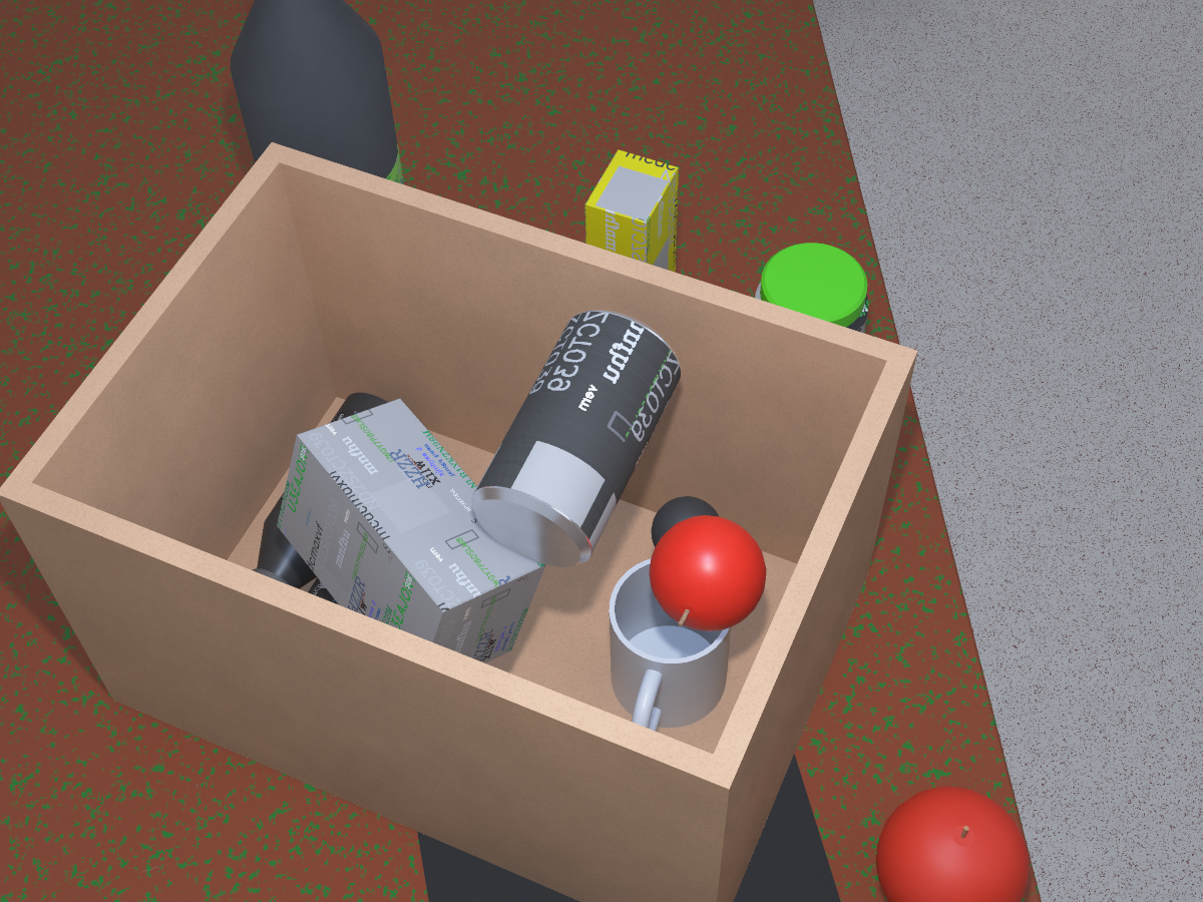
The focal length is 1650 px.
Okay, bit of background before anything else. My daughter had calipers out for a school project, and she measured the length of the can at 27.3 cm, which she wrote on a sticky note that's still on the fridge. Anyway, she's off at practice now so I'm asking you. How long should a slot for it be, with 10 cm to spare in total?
37.3 cm.
